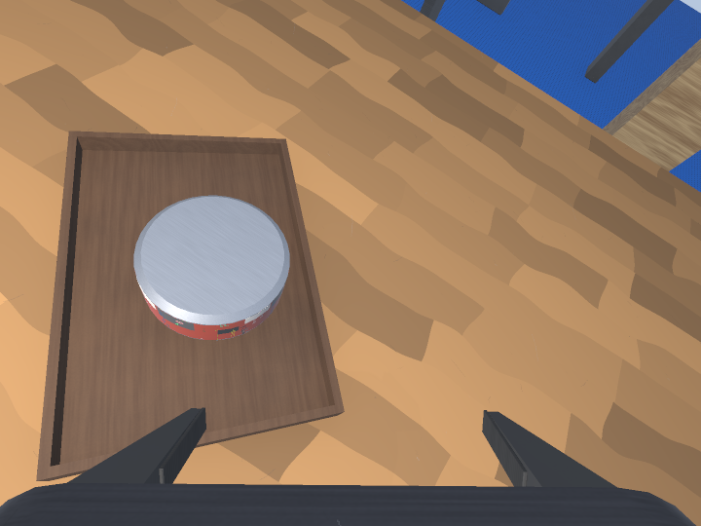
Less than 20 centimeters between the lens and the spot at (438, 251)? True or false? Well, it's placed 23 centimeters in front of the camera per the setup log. False
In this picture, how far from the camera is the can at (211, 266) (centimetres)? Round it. Approx. 16 centimeters
